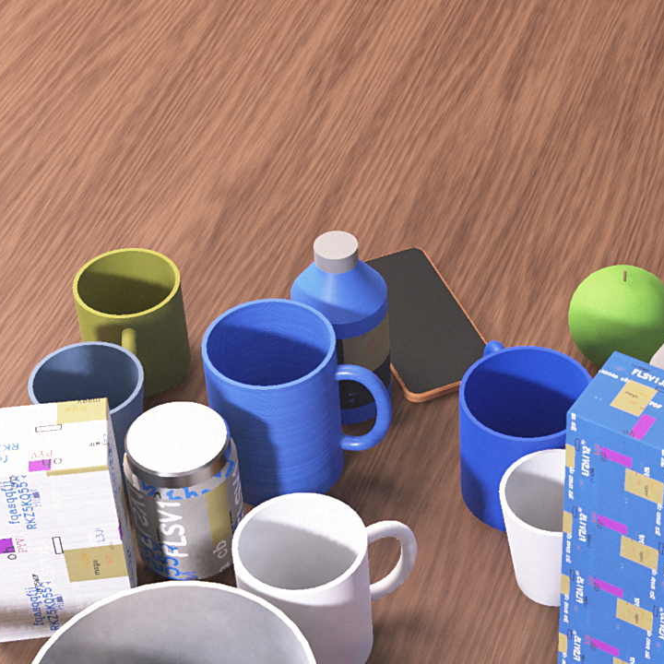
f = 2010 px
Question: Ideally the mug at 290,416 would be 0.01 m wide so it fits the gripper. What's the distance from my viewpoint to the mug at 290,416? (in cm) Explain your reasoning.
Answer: Physical size: about 9.8 cm
Endpoints: (225, 419), (366, 369)
Size in pixels = sqrt((366 - 225)^2 + (419 - 369)^2) = 150 px
Depth = focal length * physical size / size in pixels = 2010 * 9.8 / 150 = 131.3 cm
